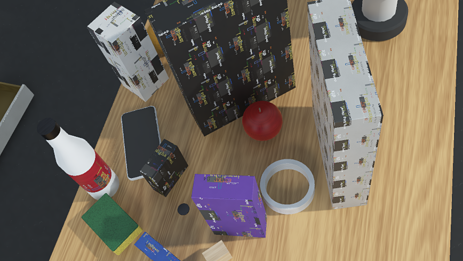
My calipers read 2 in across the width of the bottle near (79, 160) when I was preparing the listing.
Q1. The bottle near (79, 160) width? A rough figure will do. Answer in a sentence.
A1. You said it's 2 in.

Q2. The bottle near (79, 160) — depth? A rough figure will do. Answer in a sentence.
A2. The camera is 28 in from the bottle near (79, 160).

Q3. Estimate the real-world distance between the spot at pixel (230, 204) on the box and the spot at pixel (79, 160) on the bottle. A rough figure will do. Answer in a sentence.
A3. I get 9 in.

